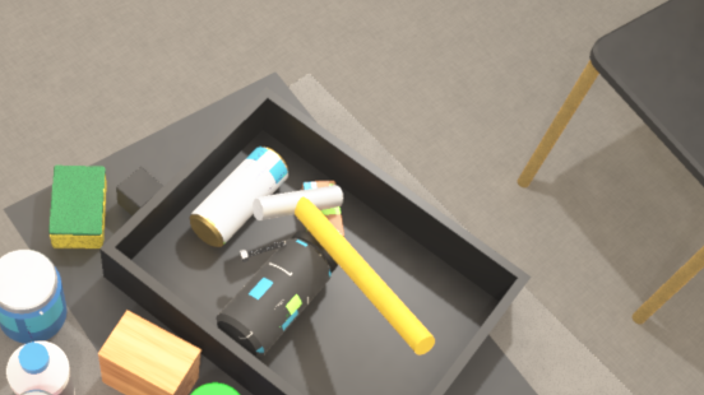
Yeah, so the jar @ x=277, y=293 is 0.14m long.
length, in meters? 0.14
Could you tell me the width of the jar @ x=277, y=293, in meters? 0.06
